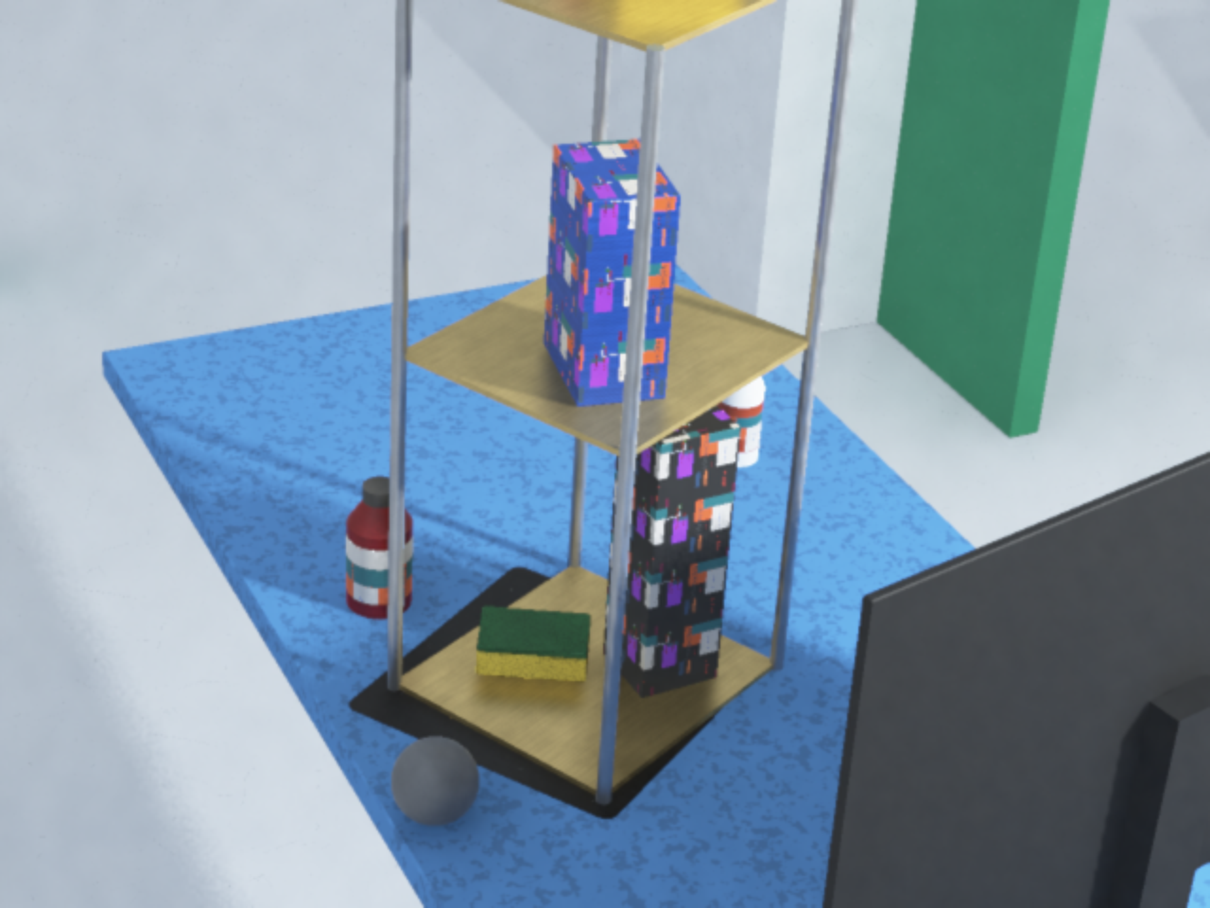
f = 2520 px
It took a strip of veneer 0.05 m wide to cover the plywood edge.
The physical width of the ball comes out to 0.06 m.
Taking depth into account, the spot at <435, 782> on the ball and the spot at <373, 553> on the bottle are 0.29 m apart.
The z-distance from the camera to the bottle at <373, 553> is 2.1 m.
